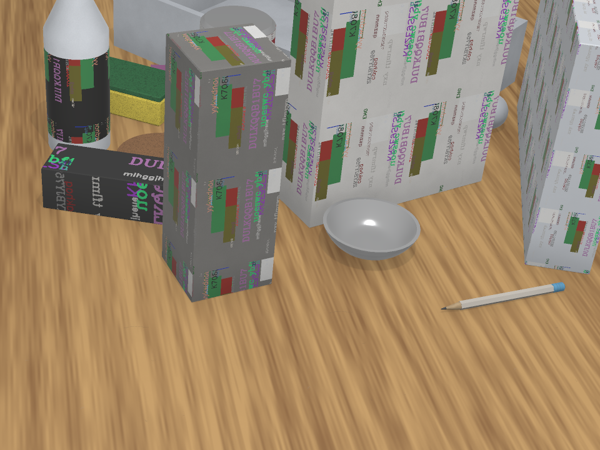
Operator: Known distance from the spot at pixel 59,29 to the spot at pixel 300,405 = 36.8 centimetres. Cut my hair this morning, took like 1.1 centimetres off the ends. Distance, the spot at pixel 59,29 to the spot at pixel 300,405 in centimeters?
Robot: 36.8
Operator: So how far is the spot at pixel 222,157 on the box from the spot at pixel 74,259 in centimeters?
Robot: 15.9
